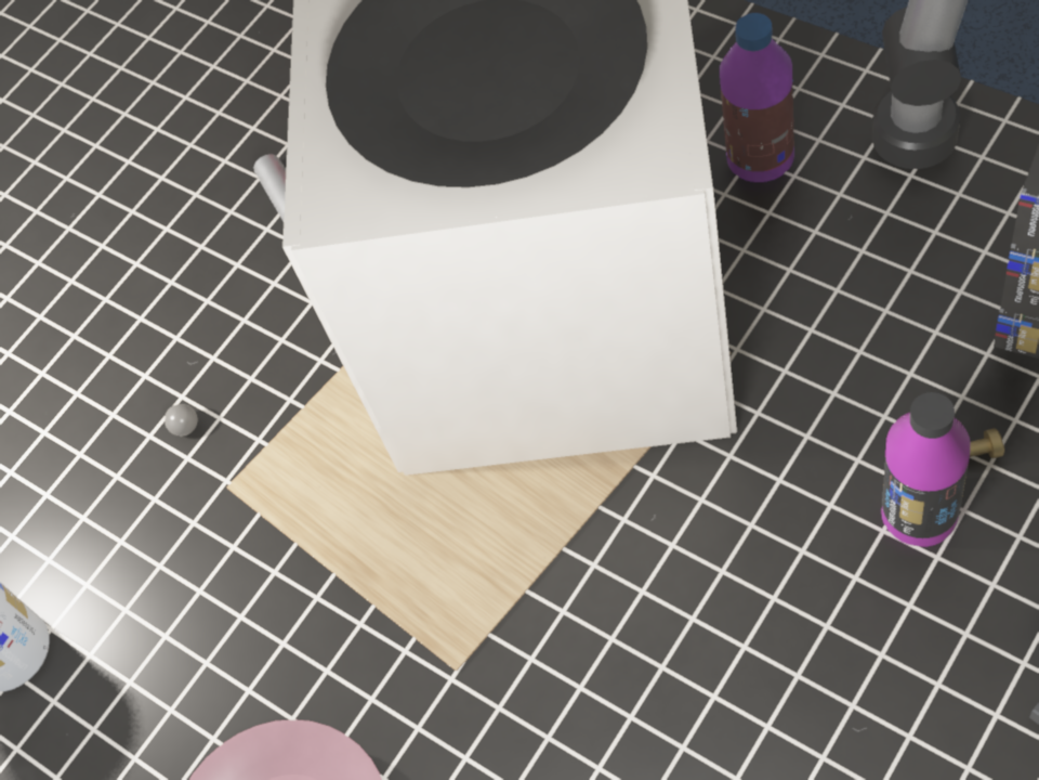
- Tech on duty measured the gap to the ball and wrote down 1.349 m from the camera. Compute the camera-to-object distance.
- It's 1.349 m away.
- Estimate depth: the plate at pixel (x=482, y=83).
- The camera is 1.07 m from the plate at pixel (x=482, y=83).
